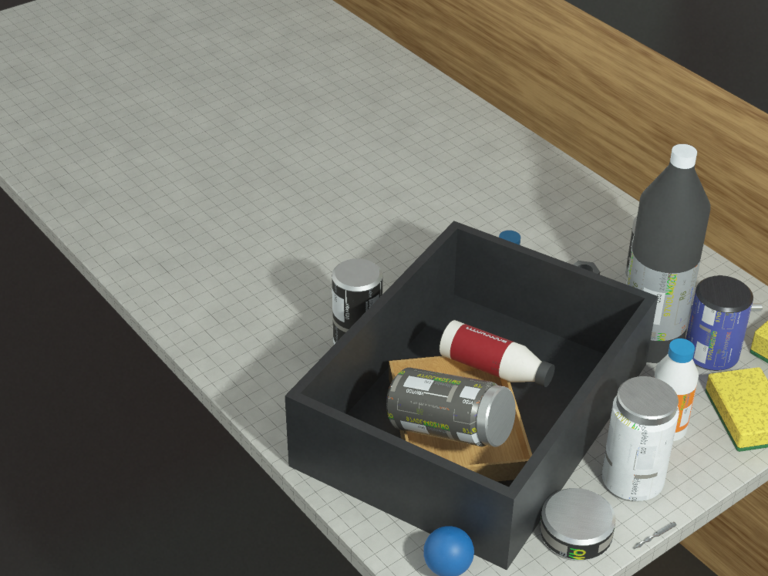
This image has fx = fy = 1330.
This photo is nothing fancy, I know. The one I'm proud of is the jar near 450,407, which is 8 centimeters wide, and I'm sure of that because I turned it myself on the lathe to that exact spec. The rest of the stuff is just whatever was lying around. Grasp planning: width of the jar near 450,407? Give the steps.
True span = 8.0 cm (your figure)
No estimate is needed, so the answer is 8.0 cm.
